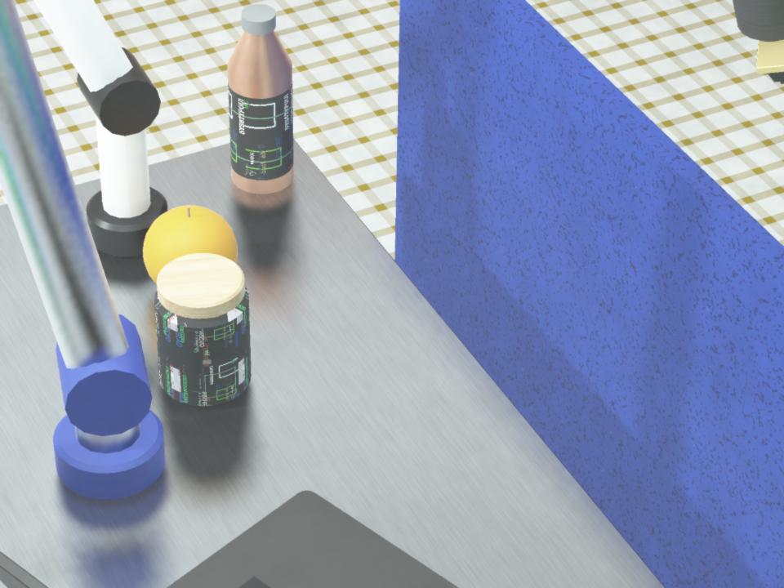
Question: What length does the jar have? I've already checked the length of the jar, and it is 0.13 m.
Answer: 0.13 m end to end.

